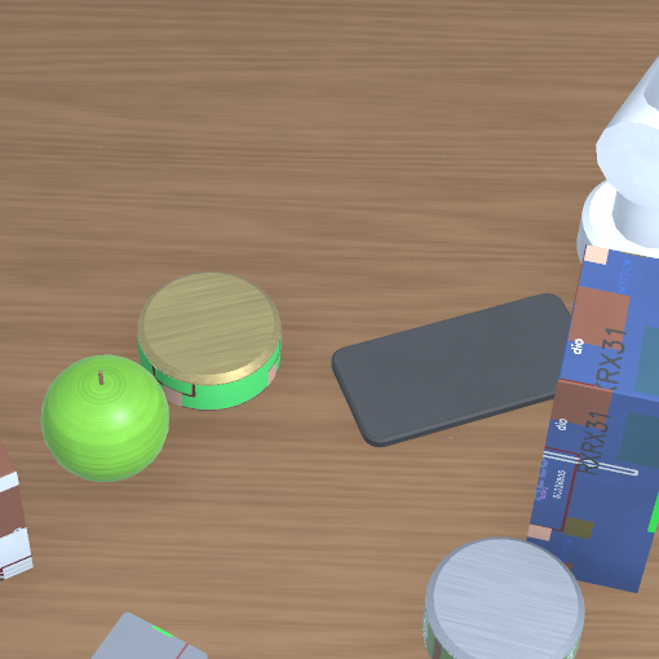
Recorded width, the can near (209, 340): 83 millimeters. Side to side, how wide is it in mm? 83 millimeters wide.
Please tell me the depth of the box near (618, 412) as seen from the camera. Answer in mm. 971 millimeters.
